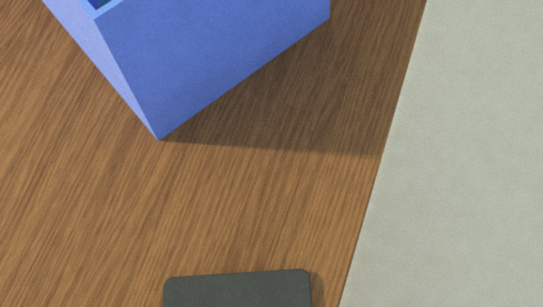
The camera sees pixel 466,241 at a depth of 57in.
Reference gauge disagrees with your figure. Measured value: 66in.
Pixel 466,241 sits 66in from the camera.
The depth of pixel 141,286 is 27in.
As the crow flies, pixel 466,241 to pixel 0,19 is 53in.
